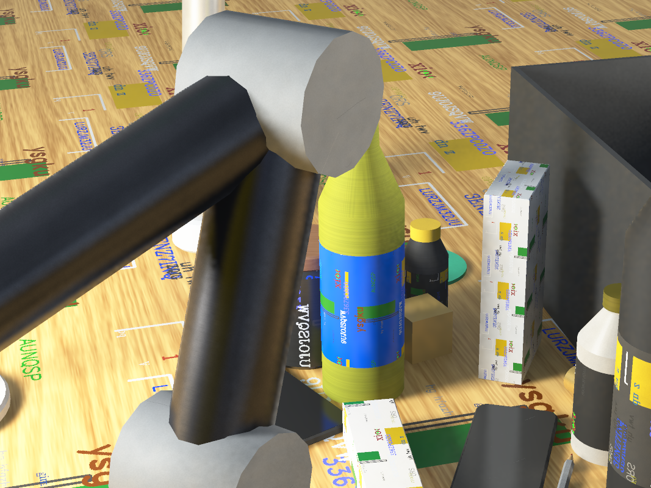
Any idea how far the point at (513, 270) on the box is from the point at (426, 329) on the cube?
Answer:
approx 12 cm
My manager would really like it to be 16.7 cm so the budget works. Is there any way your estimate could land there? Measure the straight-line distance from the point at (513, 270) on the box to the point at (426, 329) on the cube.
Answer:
I'd say 12 cm.
